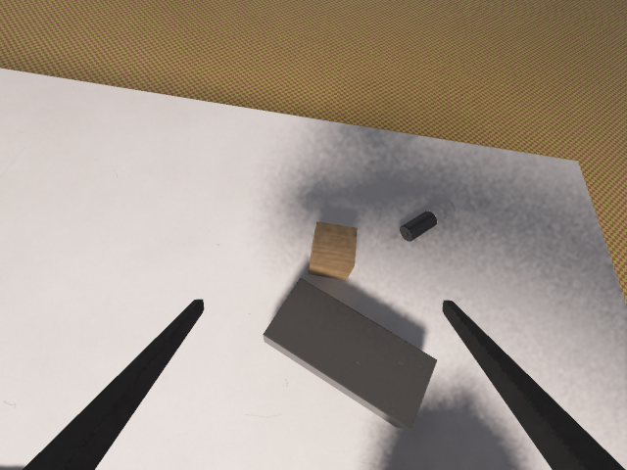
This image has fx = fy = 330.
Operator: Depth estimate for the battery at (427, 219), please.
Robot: The camera is 261 mm from the battery at (427, 219).
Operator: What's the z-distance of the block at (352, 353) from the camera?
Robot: The depth is 195 mm.
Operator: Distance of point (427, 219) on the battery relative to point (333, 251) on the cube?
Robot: It's about 89 mm.
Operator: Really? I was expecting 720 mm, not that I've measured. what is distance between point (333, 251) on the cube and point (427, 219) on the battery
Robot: Close to 89 mm.
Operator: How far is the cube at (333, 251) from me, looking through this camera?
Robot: 223 mm, roughly.
